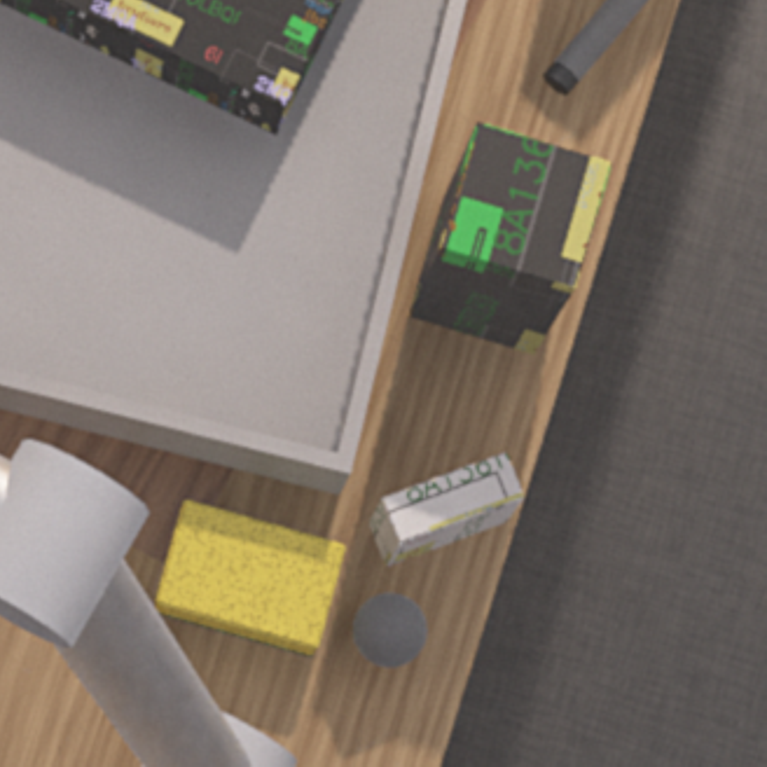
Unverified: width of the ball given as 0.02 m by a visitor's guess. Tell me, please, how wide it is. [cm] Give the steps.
Distance from the camera ~ 258.1 cm
Opposite edges: (354, 631), (426, 631)
Apparent size = 426 - 354 = 72 px
Focal length ~ 4850 px
Physical size = distance from the camera * apparent size / focal length = 258.1 * 72 / 4850 = 3.8 cm
